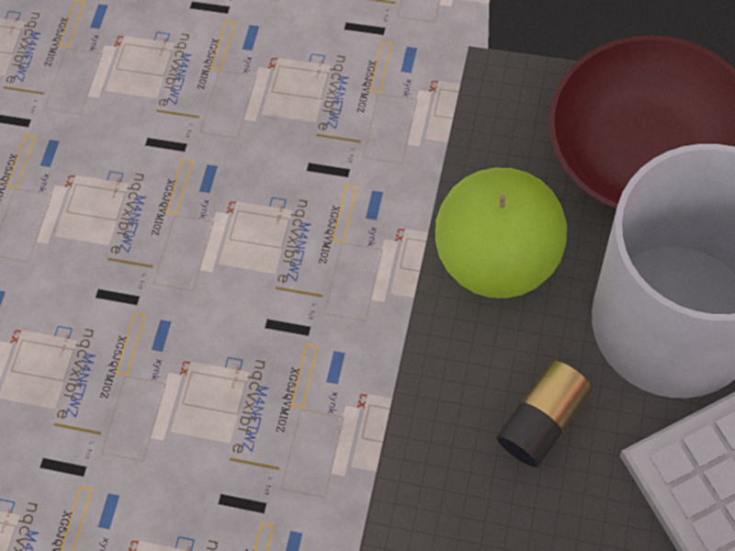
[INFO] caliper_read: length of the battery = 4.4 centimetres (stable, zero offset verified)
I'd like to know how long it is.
4.4 centimetres
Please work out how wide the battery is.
~2 centimetres
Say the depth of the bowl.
~55.7 centimetres
